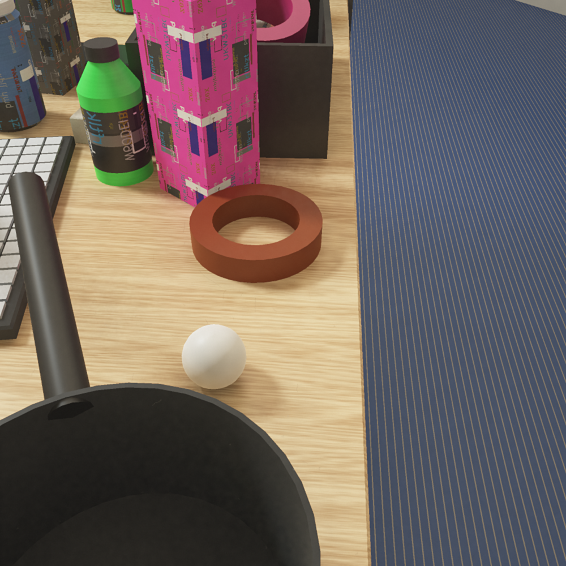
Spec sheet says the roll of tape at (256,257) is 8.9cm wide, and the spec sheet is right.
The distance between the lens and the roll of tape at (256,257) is 38.3cm.
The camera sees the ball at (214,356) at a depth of 30.4cm.
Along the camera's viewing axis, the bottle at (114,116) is 44.6cm out.
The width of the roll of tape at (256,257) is 8.9cm.
